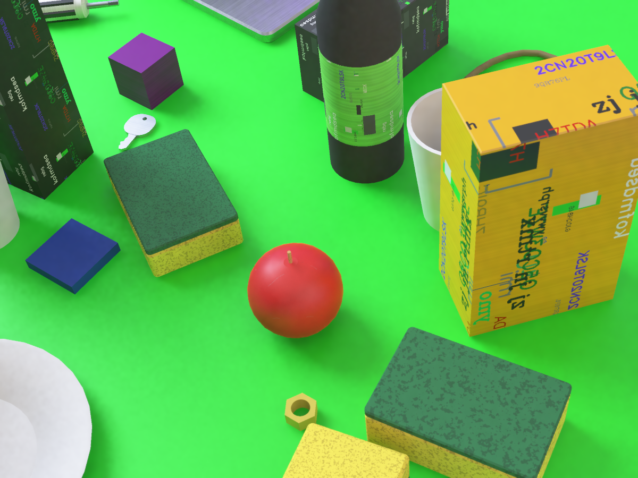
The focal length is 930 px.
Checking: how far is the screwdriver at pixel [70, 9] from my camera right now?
About 90 centimeters.
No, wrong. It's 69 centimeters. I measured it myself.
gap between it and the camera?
It's 69 centimeters away.
